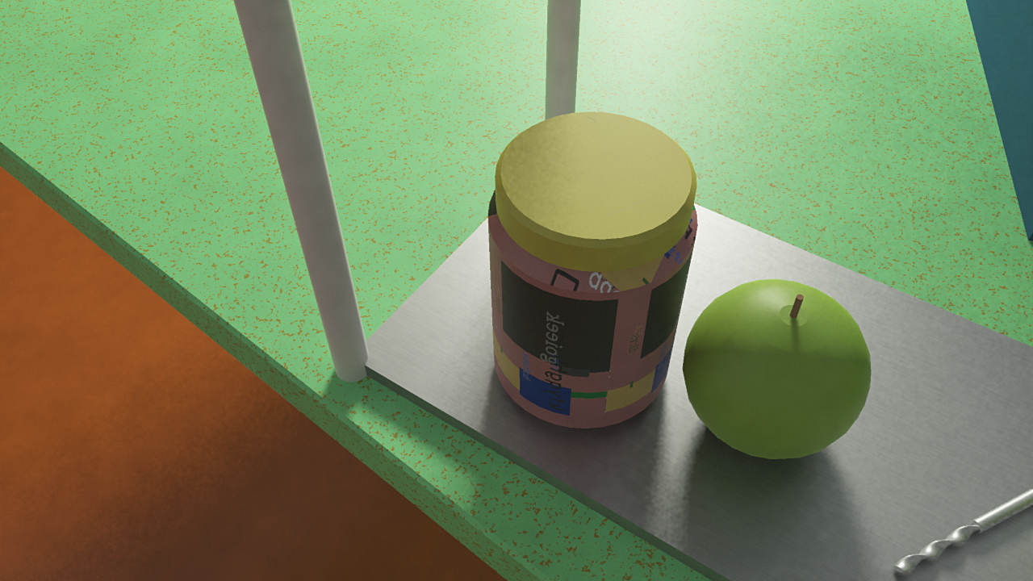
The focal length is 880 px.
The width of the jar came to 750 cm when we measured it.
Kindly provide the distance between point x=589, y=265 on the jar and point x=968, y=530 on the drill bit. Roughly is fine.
18 cm.
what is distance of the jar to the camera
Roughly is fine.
28 cm.
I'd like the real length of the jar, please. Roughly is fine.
12 cm.
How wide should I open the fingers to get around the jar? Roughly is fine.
It looks closer to 7 cm, so I'd double-check that 750 cm.
